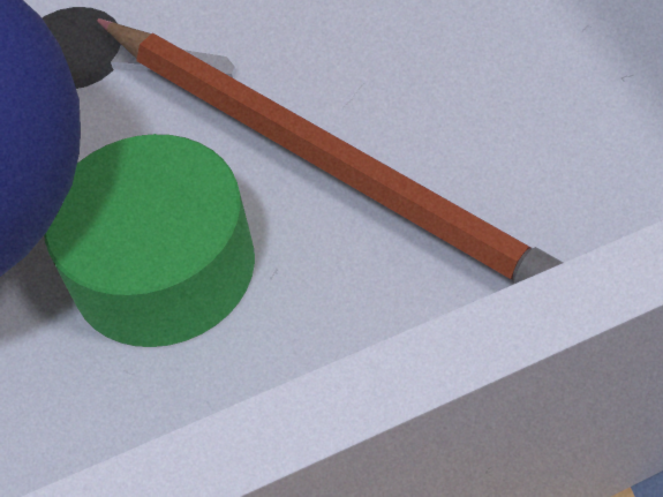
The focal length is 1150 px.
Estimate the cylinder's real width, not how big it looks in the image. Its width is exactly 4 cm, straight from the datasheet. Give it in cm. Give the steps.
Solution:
True size ≈ 4.0 cm (as stated)
So the width is 4.0 cm.
